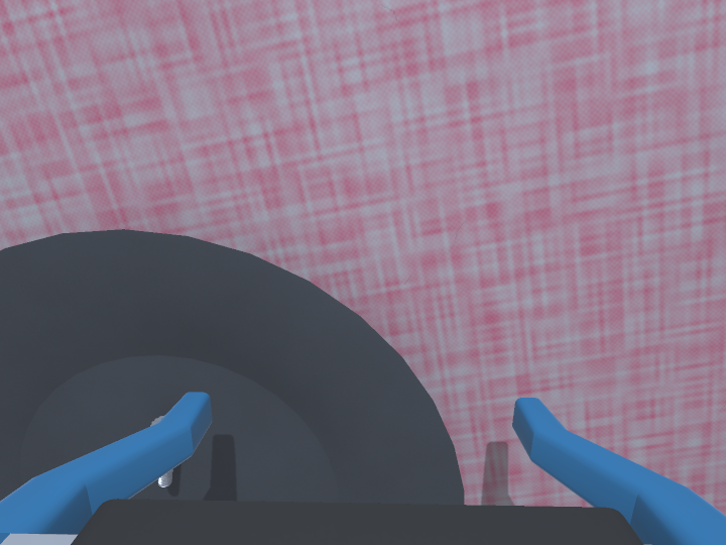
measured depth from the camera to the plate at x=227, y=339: 0.143 metres
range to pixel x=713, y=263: 0.14 metres
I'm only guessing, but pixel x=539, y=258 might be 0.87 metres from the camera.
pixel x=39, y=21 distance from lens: 0.126 metres
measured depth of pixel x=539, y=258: 0.141 metres
